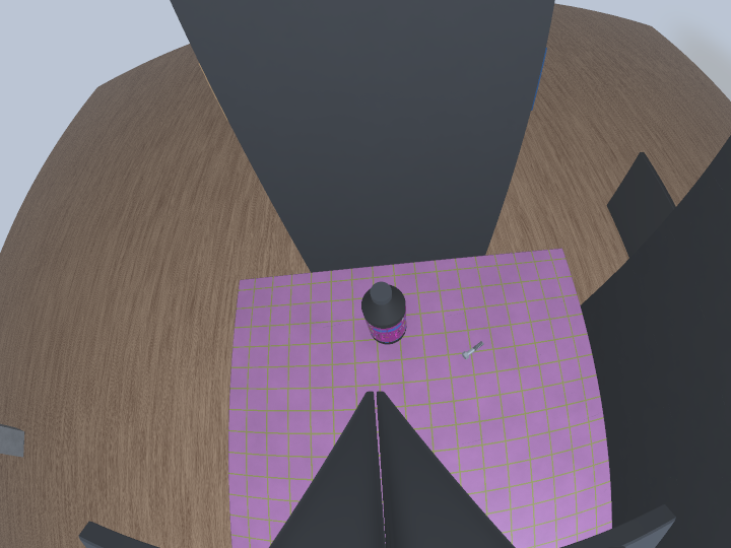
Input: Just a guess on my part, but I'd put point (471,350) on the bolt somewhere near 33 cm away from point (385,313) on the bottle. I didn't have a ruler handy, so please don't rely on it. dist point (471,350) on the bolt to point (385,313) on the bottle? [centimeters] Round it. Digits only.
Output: 19
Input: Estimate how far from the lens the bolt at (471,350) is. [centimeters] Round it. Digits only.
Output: 56
